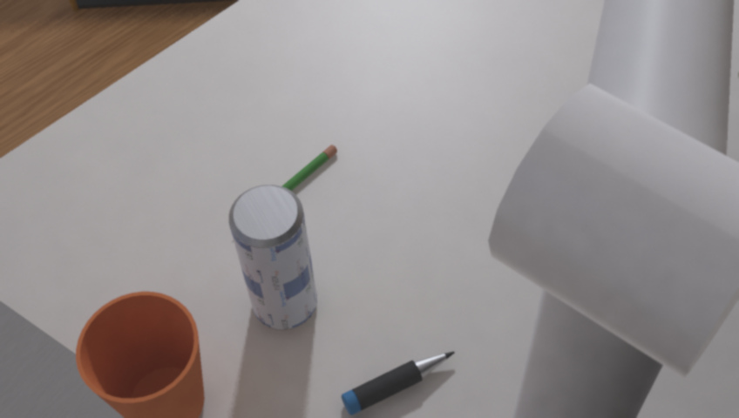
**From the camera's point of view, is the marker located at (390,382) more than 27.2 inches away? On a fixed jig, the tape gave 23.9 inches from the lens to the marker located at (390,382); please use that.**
no

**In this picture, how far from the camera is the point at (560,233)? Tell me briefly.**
The camera is 9.4 inches from the point at (560,233).

